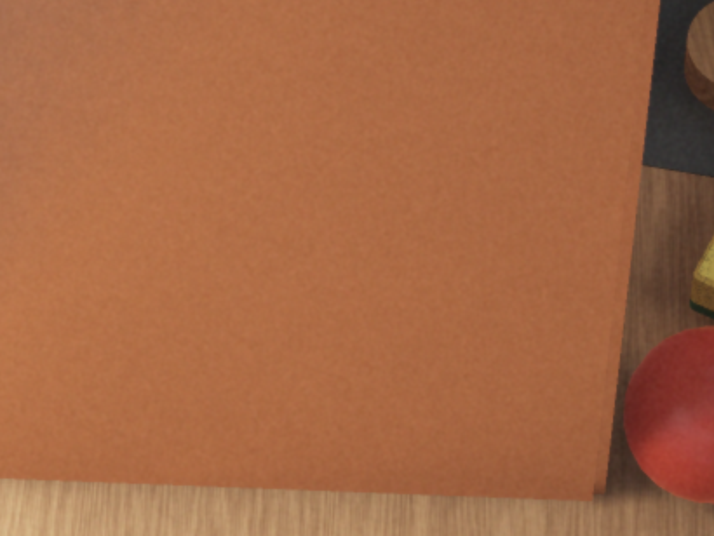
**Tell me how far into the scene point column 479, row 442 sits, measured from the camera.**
Approx. 1.55 m

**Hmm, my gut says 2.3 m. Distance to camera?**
Approx. 1.55 m

